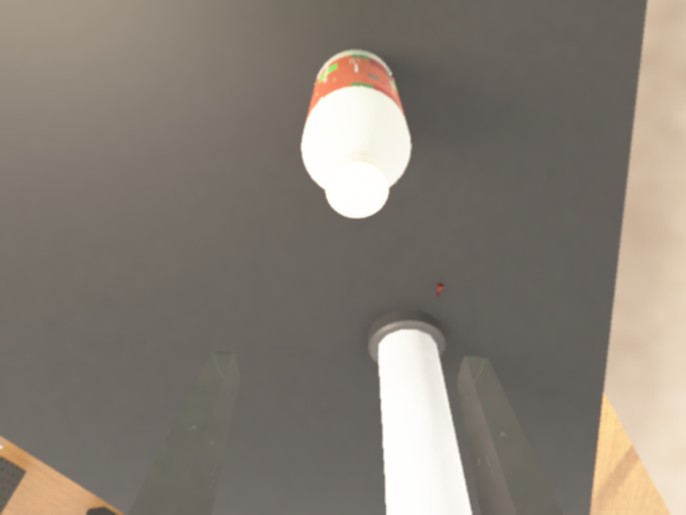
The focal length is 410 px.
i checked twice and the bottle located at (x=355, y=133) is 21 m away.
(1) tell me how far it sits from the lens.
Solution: That 21 m doesn't fit this picture. I'd estimate 21 centimeters.
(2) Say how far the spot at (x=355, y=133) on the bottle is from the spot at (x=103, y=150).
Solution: 26.2 centimeters
